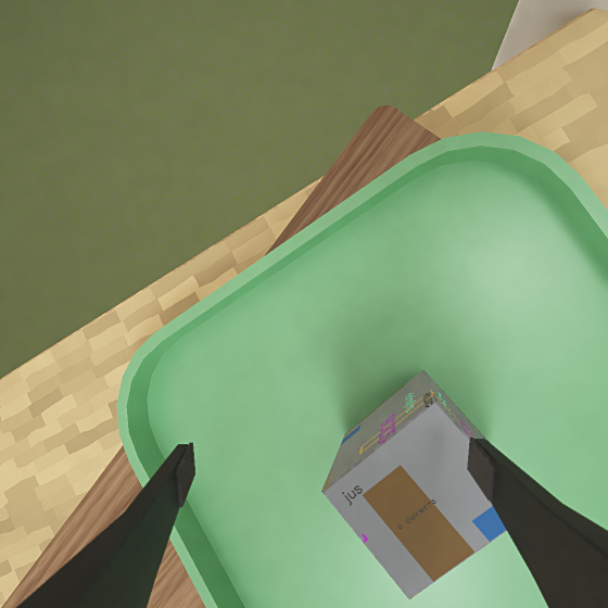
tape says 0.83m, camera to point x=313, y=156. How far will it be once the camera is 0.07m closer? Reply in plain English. That would be 0.76m.
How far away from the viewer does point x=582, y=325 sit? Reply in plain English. It's 0.155m away.
